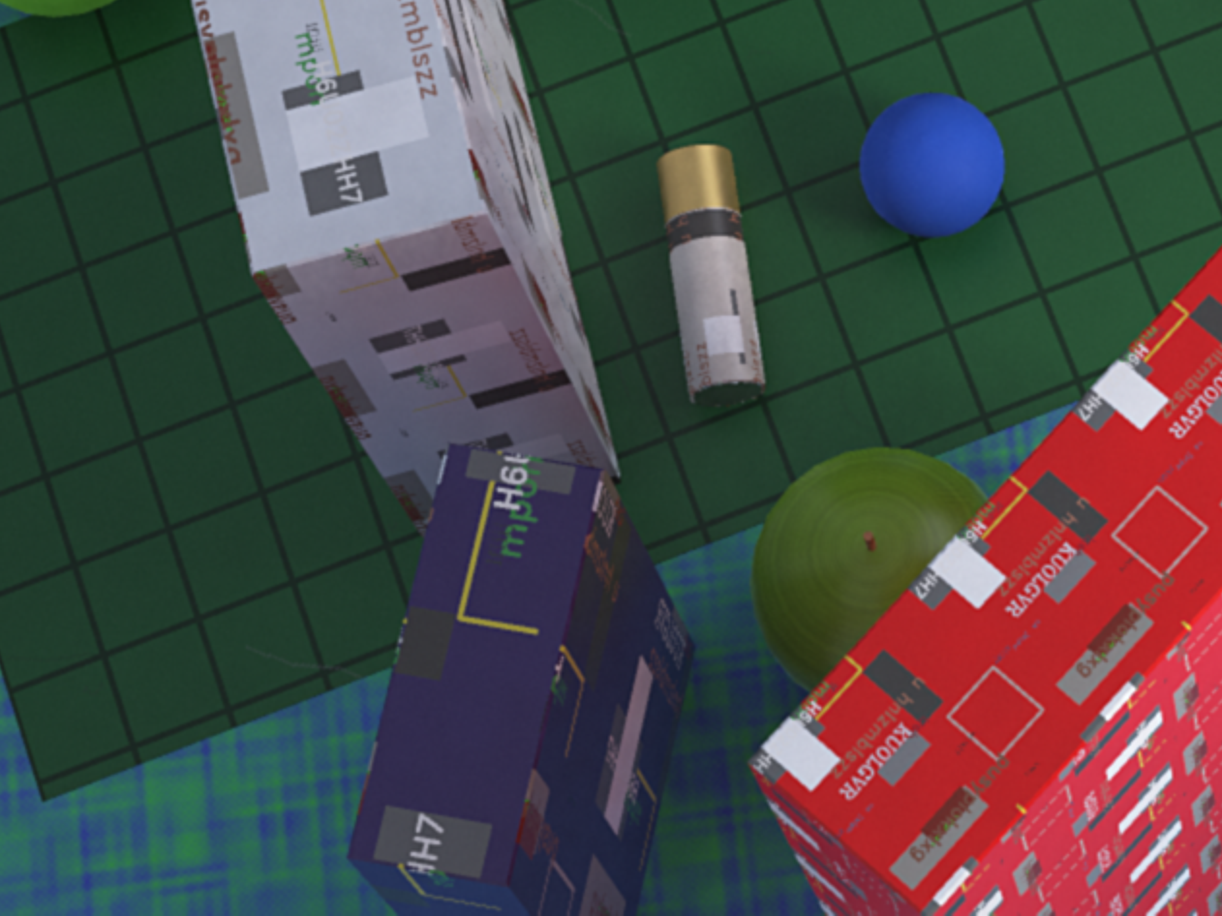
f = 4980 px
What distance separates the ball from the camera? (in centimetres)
135 cm
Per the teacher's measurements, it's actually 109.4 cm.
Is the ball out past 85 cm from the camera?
yes
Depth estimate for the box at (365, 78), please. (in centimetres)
95.3 cm
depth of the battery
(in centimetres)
110.4 cm
